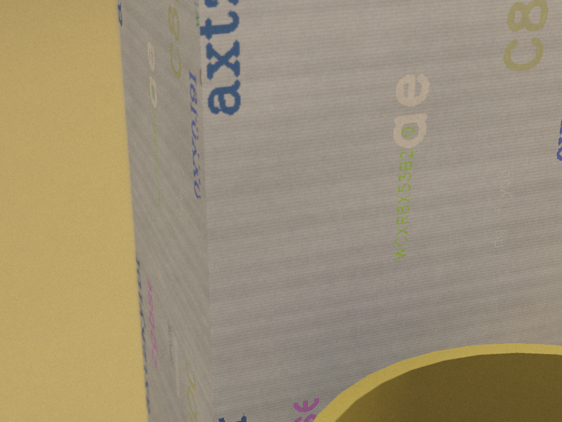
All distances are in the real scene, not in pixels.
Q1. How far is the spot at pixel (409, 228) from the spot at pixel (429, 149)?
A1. approx. 1.5 centimeters

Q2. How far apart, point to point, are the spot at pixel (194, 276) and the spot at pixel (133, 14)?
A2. approx. 5.9 centimeters

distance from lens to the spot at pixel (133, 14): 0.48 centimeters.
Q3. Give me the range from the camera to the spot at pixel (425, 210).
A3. approx. 16.5 centimeters

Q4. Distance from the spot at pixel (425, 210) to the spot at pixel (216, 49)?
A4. approx. 5.1 centimeters

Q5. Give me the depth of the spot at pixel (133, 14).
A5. I think there's been a mix-up: it looks like 18.7 centimeters, not 0.48 centimeters.

